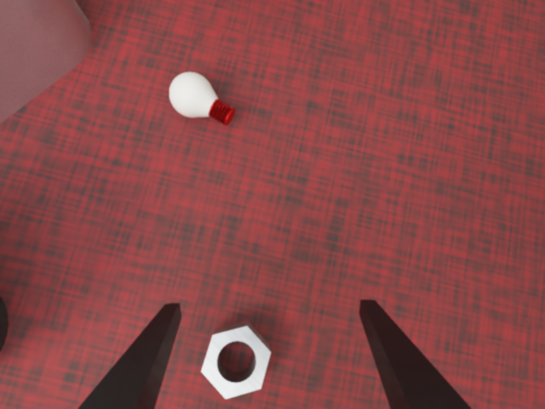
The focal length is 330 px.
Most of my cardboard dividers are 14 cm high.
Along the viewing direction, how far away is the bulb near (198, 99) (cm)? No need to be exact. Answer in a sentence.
The depth of the bulb near (198, 99) is 19 cm.
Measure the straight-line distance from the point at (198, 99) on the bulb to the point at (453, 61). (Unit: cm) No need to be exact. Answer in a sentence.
The vector from the point at (198, 99) on the bulb to the point at (453, 61) has a length of 18 cm.
